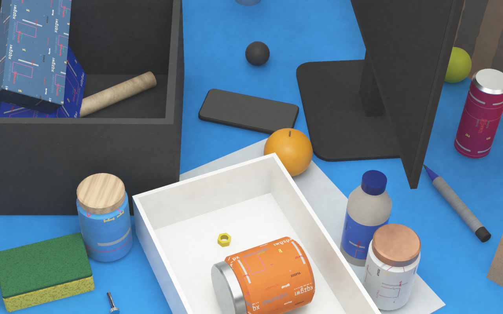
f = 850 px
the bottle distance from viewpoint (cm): 103.3
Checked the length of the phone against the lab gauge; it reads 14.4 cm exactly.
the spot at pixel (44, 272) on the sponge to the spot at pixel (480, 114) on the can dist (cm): 62.2
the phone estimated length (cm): 14.4
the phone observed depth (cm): 129.1
